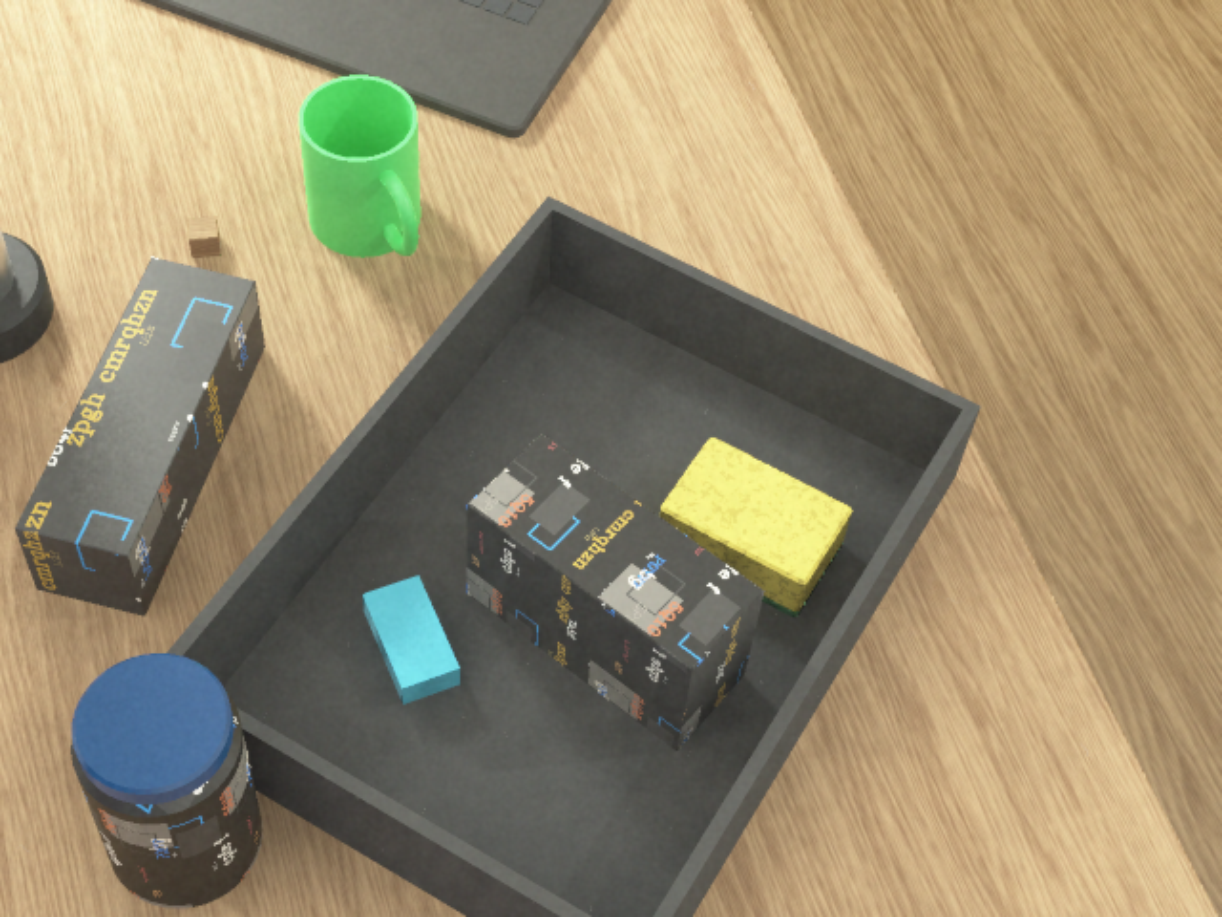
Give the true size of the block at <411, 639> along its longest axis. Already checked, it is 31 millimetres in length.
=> 31 millimetres.
